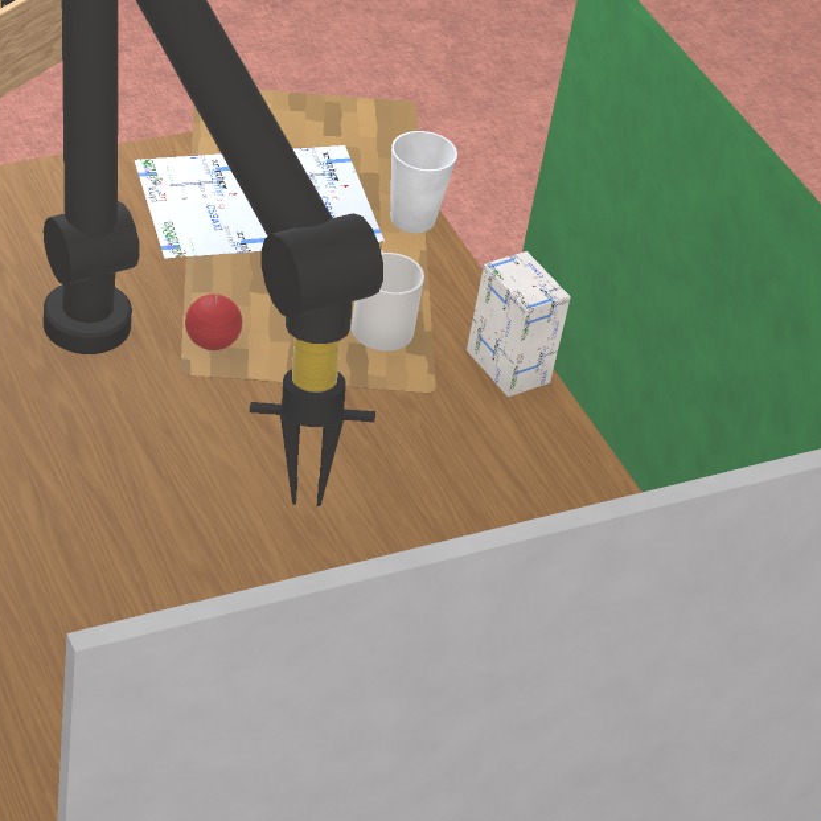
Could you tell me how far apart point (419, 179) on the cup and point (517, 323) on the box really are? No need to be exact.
Around 0.3 metres
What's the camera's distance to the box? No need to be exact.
Around 2.8 metres
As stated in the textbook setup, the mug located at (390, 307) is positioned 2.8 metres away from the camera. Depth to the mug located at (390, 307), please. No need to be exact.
2.8 metres
